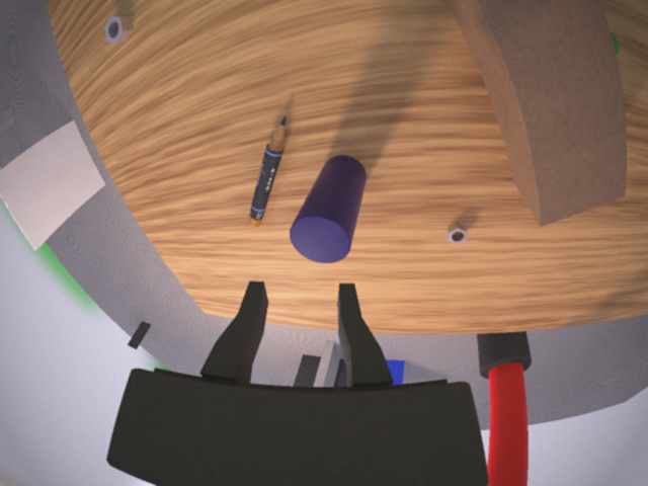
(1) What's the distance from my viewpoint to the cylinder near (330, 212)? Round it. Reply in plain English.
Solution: About 0.14 m from the camera.
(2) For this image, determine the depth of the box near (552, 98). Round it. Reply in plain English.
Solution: I'd say 0.08 m.
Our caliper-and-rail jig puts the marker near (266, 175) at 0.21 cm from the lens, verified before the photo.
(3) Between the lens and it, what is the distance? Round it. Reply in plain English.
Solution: Roughly 0.21 m. The 0.21 cm figure must have the wrong number or unit.
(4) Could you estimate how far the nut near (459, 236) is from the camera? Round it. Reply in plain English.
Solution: Roughly 0.22 m from the viewpoint.
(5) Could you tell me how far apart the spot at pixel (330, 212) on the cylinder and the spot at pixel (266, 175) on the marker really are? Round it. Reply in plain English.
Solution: Roughly 0.09 m.
